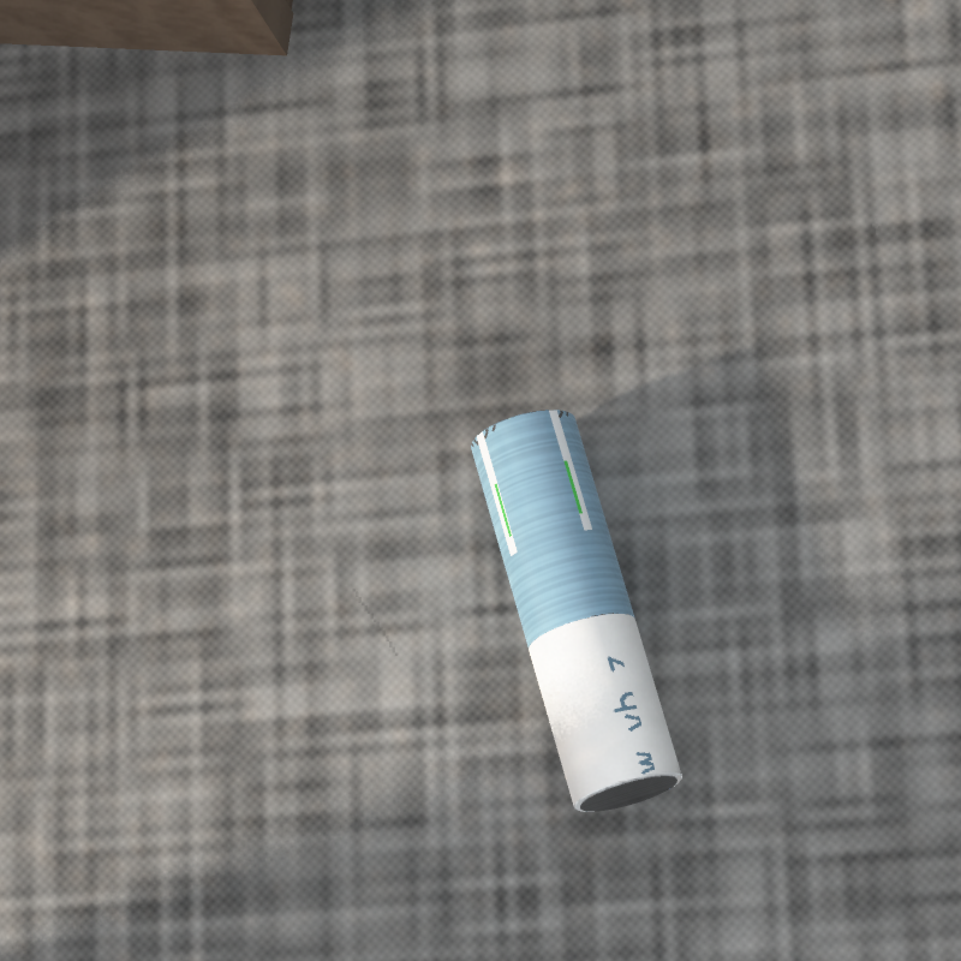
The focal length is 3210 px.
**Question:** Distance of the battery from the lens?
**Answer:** 52.2 cm

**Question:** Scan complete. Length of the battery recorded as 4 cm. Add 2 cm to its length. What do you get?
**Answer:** 6 cm

